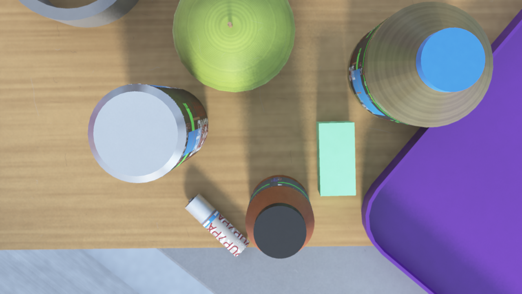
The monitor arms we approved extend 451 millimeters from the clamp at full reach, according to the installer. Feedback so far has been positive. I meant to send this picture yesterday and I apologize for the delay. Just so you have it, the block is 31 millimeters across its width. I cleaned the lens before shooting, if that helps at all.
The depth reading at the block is 613 millimeters.
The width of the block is 31 millimeters.
